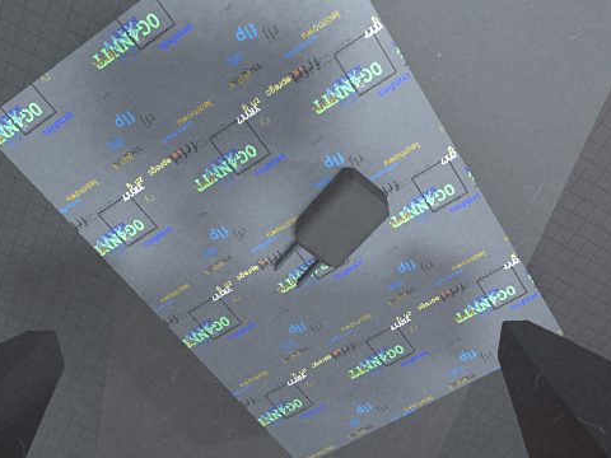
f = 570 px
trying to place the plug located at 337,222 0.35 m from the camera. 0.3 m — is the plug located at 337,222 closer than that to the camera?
yes

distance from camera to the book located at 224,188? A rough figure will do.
0.25 m

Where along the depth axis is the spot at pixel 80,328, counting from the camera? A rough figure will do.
0.31 m

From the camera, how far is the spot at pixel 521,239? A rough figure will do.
0.28 m

